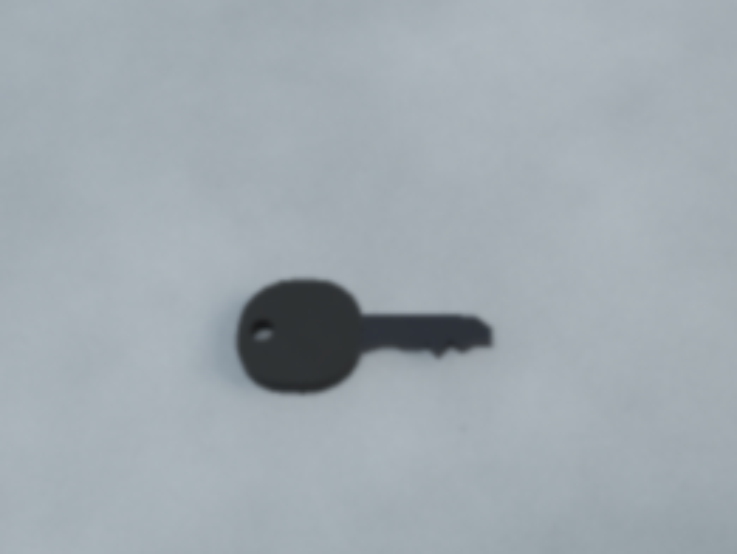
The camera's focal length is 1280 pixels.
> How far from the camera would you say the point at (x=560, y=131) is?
23.2cm.
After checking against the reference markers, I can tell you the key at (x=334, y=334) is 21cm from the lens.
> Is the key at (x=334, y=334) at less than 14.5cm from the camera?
No.
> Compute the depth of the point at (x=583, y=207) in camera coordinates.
22.6cm.
